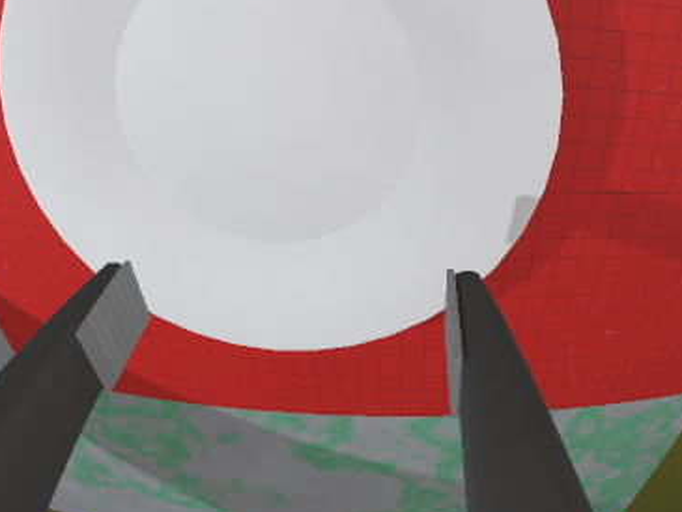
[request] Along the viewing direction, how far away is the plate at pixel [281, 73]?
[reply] Roughly 166 millimeters from the viewpoint.
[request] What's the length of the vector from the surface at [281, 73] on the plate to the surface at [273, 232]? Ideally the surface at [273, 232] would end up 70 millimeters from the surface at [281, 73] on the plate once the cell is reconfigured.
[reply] Close to 66 millimeters.
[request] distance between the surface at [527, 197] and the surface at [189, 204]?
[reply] 130 millimeters
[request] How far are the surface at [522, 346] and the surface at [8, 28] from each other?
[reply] Just about 259 millimeters.
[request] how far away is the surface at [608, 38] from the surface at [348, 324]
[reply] They're about 148 millimeters apart.
